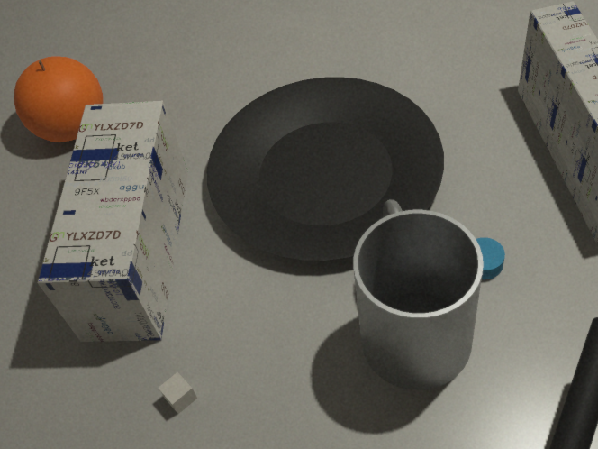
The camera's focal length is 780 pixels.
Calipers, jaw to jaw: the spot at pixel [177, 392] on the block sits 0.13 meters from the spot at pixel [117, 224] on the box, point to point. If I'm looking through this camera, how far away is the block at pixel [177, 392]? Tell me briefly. 0.57 meters.
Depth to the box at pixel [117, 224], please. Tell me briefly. 0.57 meters.
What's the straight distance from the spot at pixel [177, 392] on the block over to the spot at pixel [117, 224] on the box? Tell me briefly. Straight line: 0.13 meters.
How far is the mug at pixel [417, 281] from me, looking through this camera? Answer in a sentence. It's 0.6 meters away.
